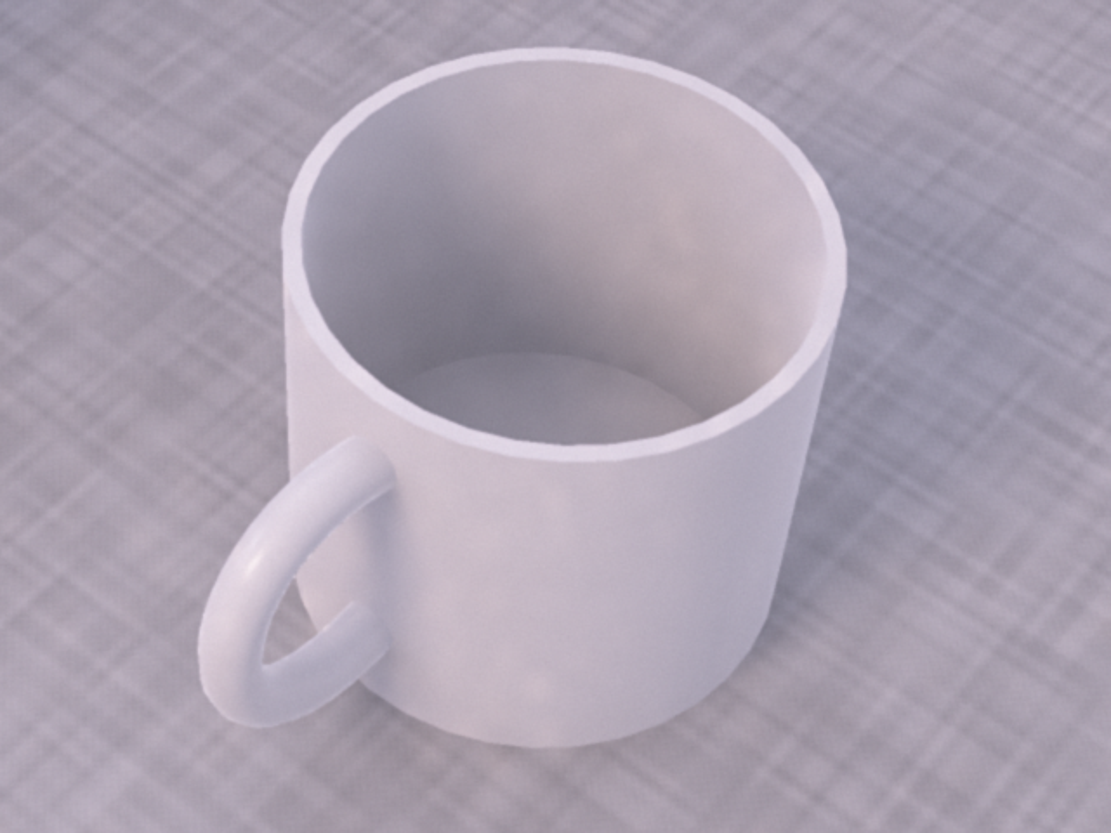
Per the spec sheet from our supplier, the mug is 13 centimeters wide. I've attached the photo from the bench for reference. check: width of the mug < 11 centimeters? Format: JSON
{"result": false}

